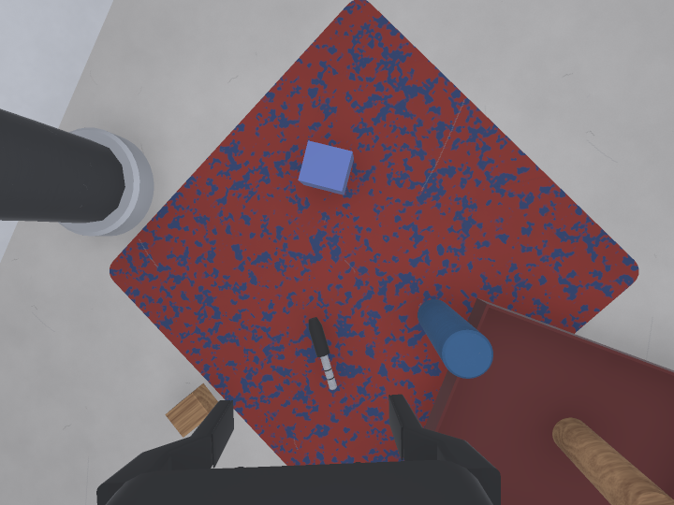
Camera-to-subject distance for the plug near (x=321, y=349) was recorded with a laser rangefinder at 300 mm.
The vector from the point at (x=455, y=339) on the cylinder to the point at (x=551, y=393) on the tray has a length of 171 mm.
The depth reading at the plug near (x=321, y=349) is 300 mm.
